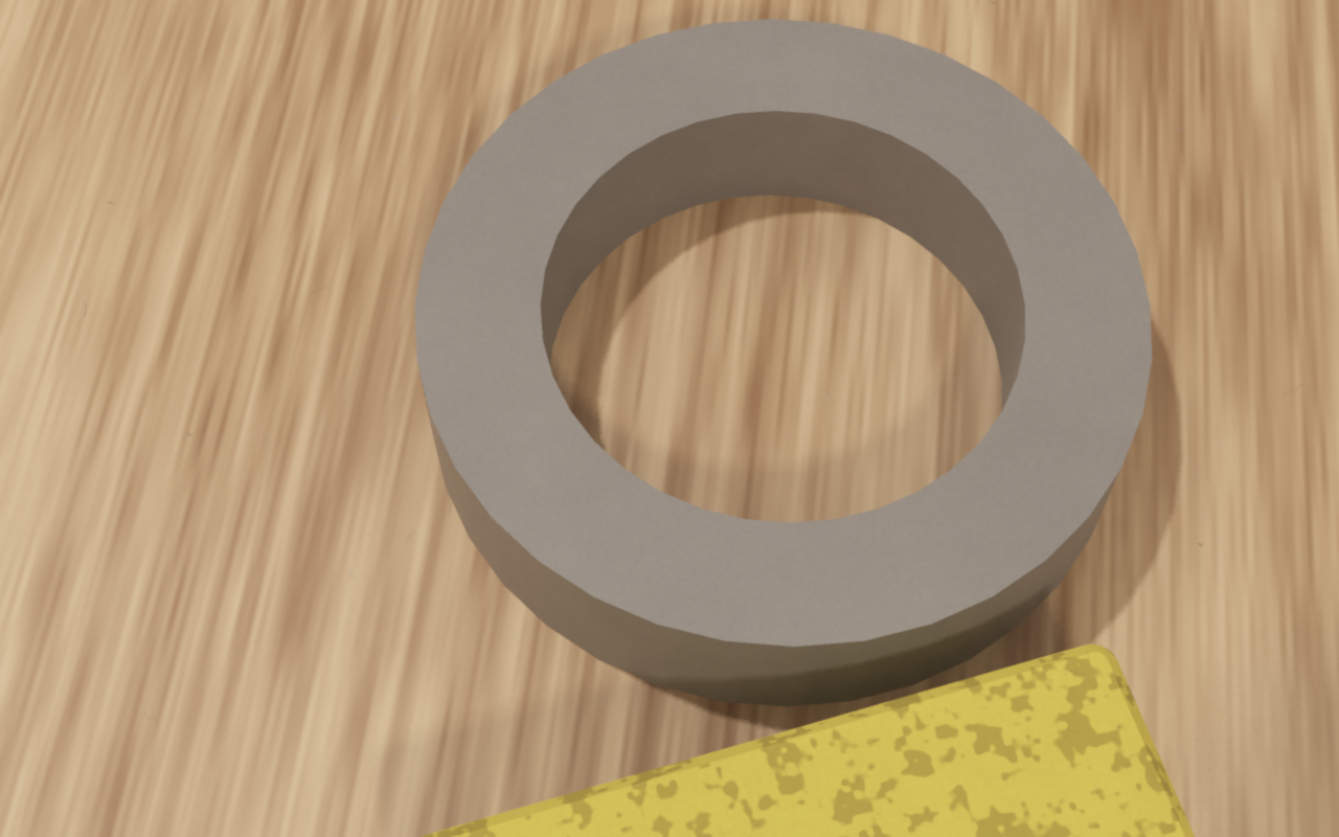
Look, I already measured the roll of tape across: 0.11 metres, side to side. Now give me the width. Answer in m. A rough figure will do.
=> 0.11 metres
